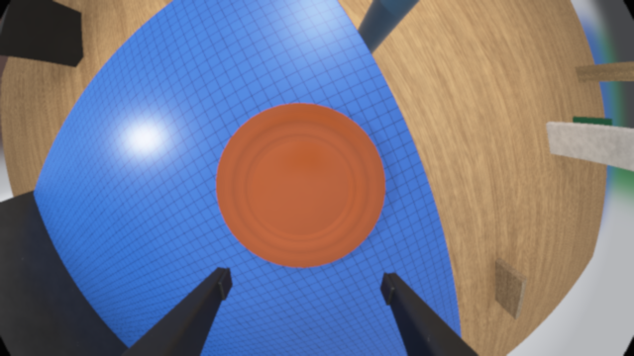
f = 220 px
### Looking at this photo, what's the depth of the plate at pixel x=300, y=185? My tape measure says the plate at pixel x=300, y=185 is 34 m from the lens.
That 34 m doesn't fit this picture. I'd estimate 34cm.

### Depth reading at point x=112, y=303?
39cm

